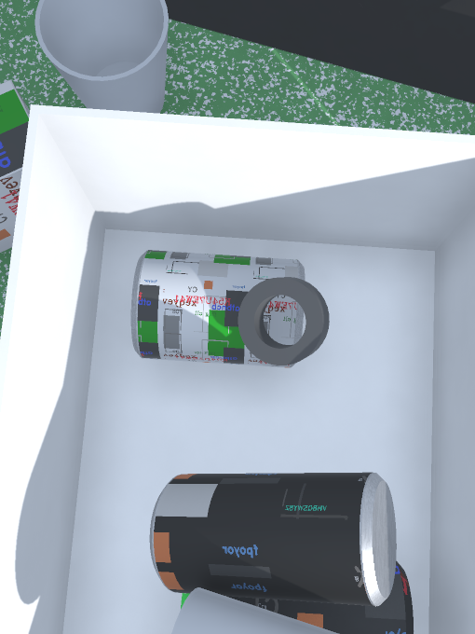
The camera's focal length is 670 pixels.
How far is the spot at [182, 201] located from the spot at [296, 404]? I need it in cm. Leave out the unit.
16.4
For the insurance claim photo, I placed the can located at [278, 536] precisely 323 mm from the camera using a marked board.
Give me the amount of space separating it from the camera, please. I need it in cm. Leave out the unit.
32.3
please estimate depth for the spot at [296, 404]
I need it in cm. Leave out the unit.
48.1
